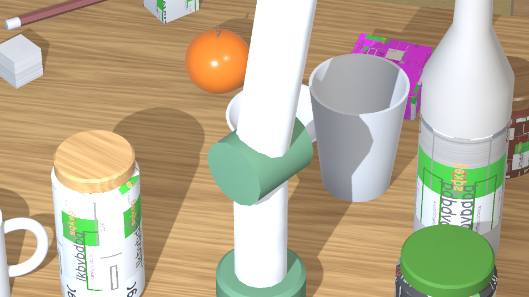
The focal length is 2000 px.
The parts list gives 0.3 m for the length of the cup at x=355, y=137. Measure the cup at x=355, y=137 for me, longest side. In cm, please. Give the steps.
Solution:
Physical span = 30.0 cm (as stated)
Answer: 30.0 cm
